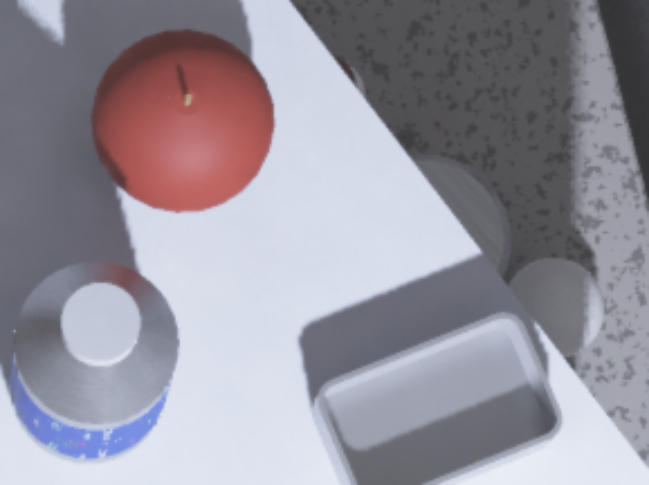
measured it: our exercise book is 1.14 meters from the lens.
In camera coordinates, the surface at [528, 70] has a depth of 2.36 meters.
